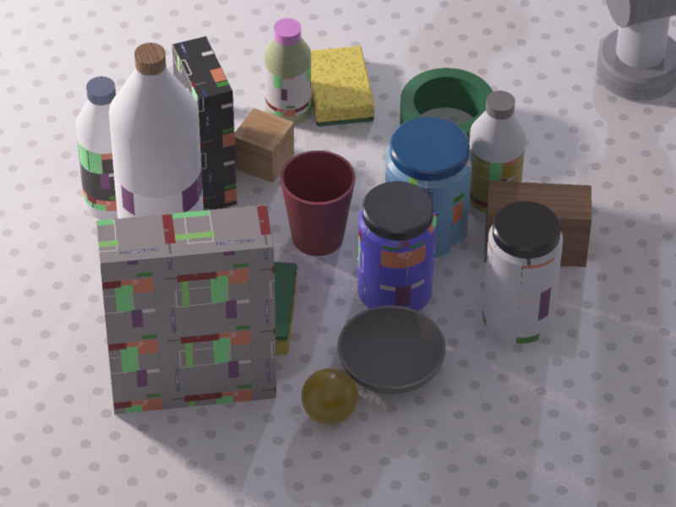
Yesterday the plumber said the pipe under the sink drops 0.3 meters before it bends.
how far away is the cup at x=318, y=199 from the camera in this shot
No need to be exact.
Approx. 2.6 meters
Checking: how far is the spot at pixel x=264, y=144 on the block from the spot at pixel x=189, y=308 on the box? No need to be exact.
Approx. 0.3 meters
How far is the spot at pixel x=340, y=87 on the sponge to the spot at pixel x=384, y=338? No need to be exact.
Approx. 0.4 meters
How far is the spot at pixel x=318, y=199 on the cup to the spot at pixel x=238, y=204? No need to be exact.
Approx. 0.1 meters
